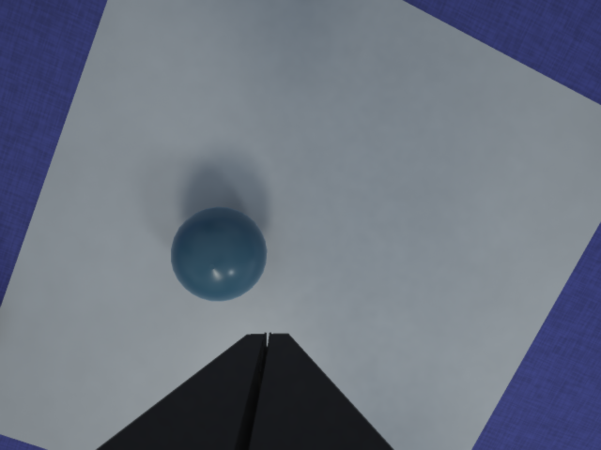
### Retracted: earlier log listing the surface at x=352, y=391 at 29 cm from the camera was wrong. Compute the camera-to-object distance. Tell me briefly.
Seen from the camera, the surface at x=352, y=391 lies at a depth of 33.4 cm.

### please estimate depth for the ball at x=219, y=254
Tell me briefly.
The distance from the camera to the ball at x=219, y=254 is 24 cm.

